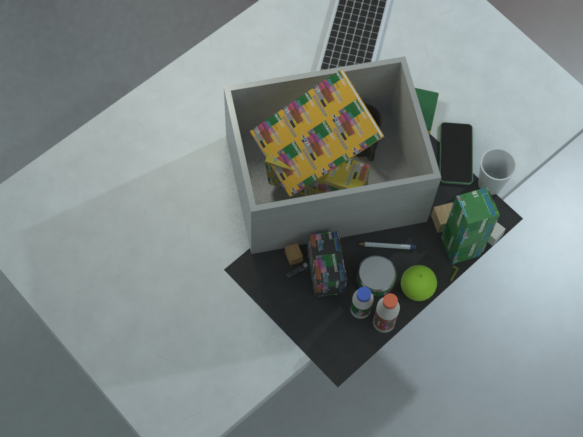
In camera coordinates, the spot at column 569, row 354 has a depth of 319 cm.
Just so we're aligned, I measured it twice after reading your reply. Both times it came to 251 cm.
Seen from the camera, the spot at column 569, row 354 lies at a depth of 251 cm.
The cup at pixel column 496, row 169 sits 205 cm from the camera.
